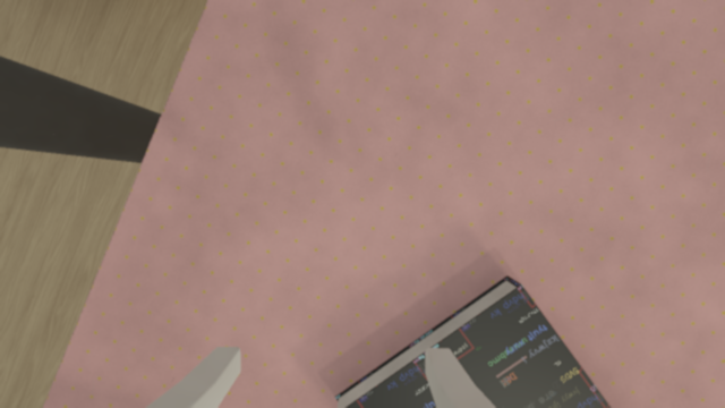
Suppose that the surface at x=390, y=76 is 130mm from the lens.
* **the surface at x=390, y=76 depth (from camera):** 130mm.
